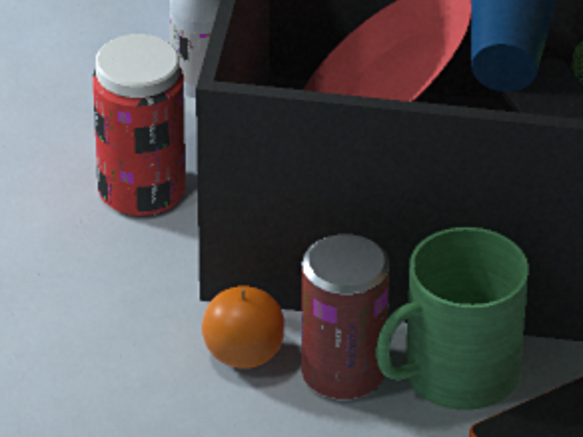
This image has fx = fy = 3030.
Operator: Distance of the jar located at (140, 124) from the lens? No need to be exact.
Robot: 2.4 meters or so.
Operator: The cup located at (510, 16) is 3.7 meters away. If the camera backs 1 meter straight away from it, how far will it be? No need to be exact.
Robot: That comes to 4.7 meters.
